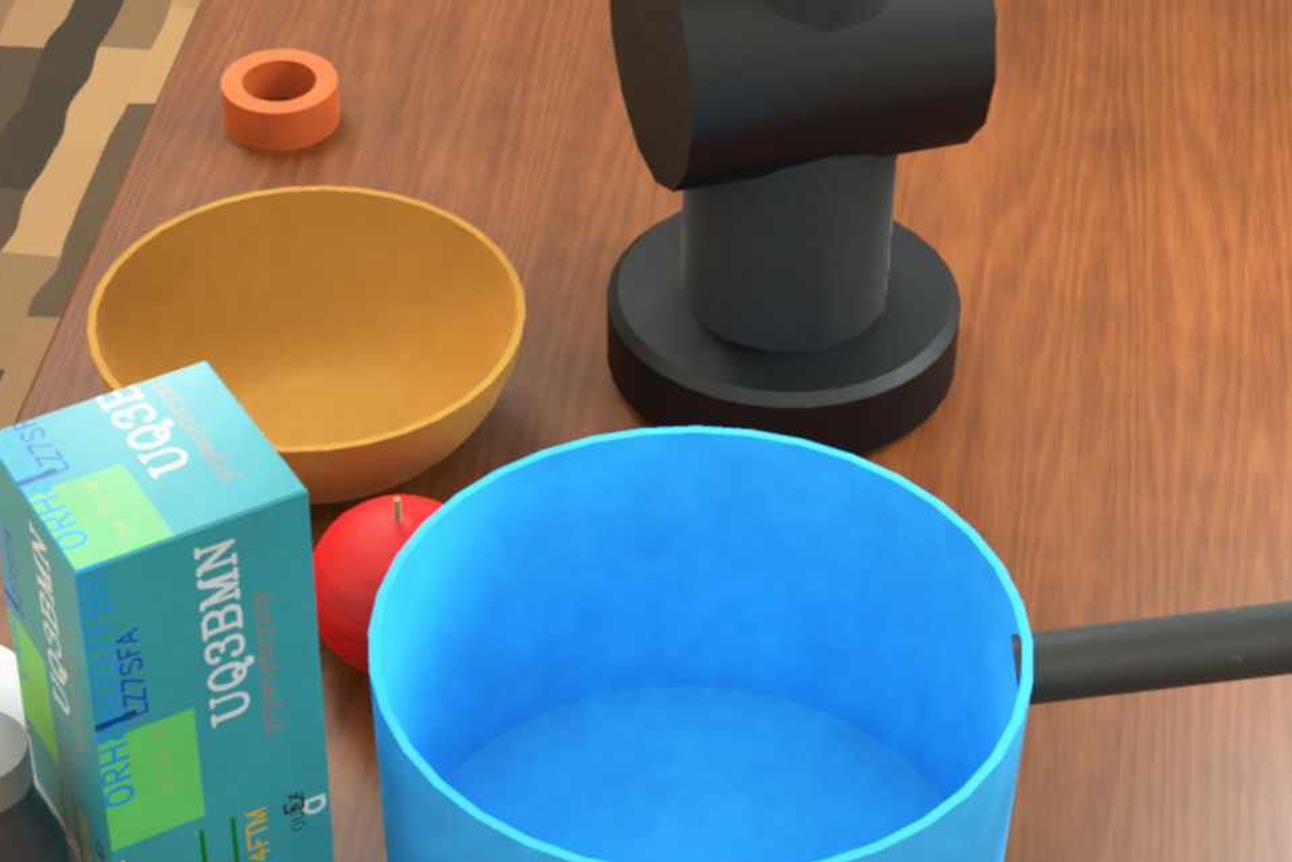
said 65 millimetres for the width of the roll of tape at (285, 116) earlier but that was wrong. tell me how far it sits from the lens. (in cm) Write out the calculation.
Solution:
Real span ≈ 4.9 cm
Edge pixels: (223, 100), (338, 100)
Apparent span = 338 - 223 = 115 px
Focal length ≈ 3230 px
Distance = focal length × real span / apparent span = 3230 × 4.9 / 115 = 137.6 cm
